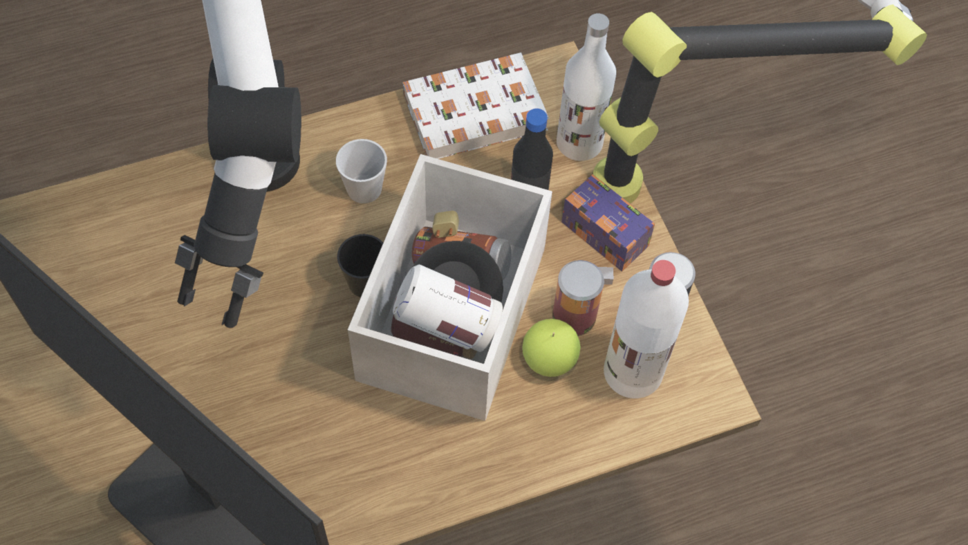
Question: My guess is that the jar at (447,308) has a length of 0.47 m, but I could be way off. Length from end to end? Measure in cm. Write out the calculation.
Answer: Distance from the camera ~ 177.0 cm
Endpoints: (399, 288), (496, 329)
Span in pixels = sqrt((496 - 399)**2 + (329 - 288)**2) = 105 px
Focal length ~ 1310 px
Real span = distance from the camera * span in pixels / focal length = 177.0 * 105 / 1310 = 14.2 cm
